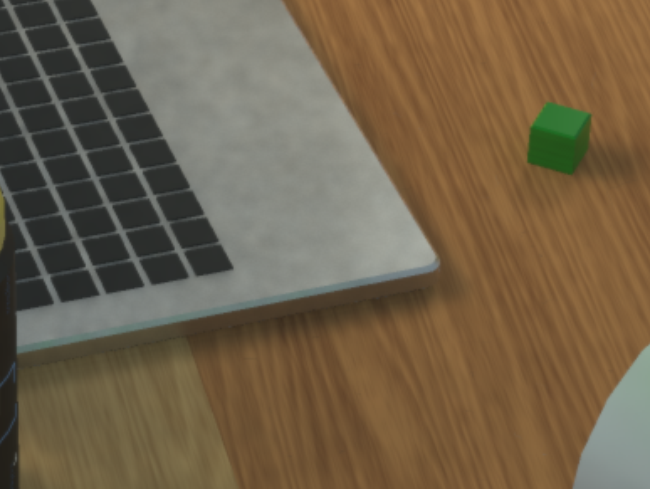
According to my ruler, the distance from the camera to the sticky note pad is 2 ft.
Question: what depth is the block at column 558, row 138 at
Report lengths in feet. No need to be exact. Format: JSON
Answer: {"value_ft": 5}

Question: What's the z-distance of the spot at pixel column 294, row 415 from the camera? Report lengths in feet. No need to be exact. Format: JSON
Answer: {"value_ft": 4}

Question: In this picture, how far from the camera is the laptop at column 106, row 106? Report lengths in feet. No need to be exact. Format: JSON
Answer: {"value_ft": 5}

